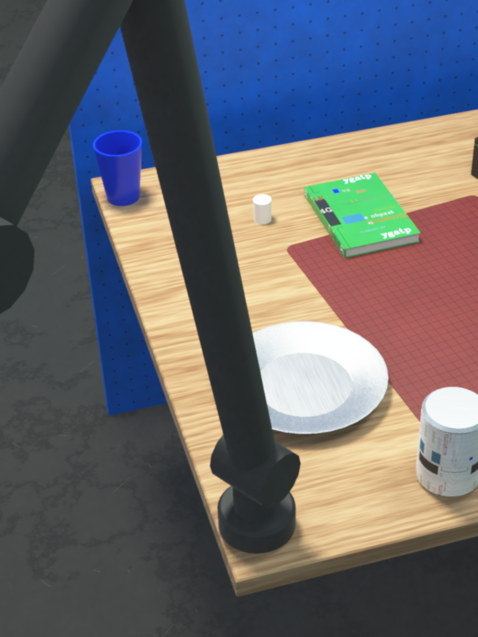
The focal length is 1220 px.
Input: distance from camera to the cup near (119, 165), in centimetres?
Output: 181.5 cm
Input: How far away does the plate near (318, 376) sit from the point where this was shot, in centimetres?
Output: 155.4 cm
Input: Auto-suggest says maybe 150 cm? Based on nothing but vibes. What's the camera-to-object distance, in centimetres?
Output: 155.4 cm
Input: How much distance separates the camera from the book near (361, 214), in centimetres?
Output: 180.5 cm
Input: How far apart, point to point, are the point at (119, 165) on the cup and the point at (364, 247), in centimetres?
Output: 38.4 cm
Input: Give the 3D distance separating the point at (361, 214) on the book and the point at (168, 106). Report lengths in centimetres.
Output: 90.6 cm
